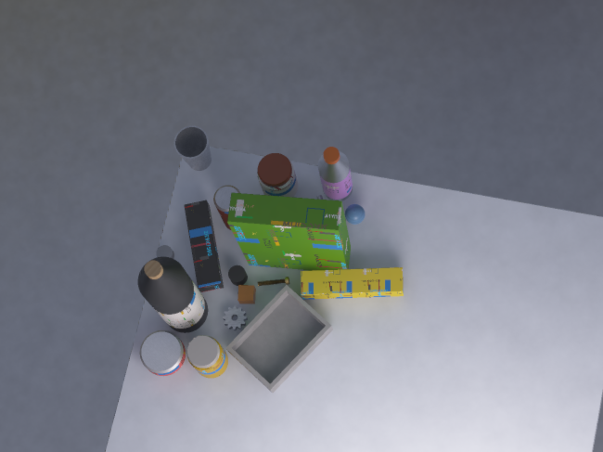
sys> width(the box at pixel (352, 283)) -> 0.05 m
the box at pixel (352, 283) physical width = 0.05 m
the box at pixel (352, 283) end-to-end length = 0.18 m
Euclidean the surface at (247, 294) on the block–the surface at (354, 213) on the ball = 0.24 m
